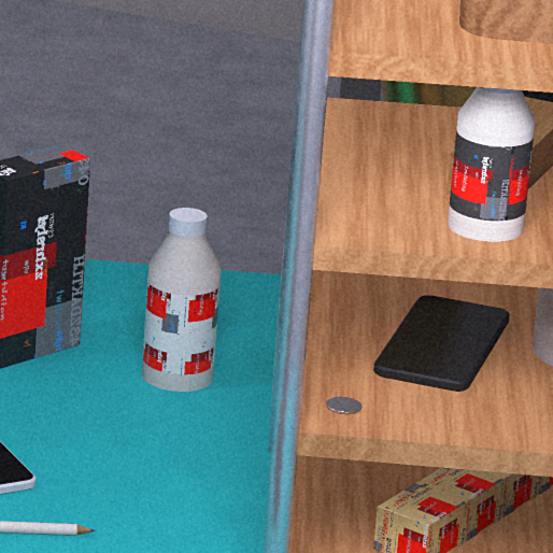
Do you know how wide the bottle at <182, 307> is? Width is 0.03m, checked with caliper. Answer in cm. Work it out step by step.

Physical size: about 3.0 cm (given)
There's nothing to calculate: the width is 3.0 cm.
